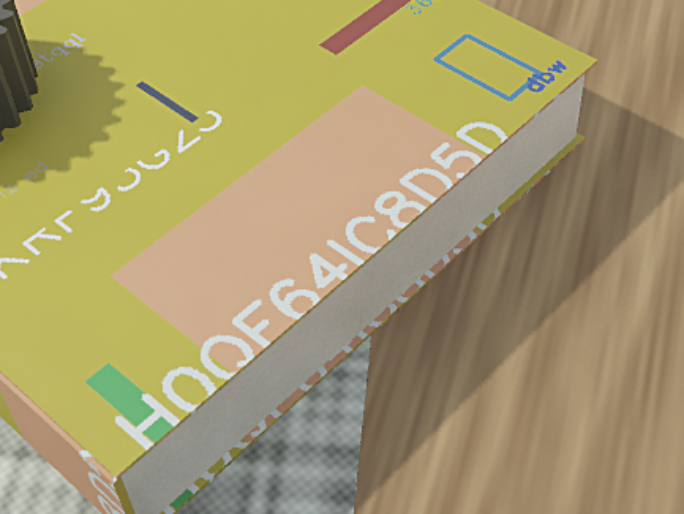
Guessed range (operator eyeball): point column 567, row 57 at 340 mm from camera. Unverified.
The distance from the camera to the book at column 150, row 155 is 264 mm.
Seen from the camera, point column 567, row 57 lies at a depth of 280 mm.
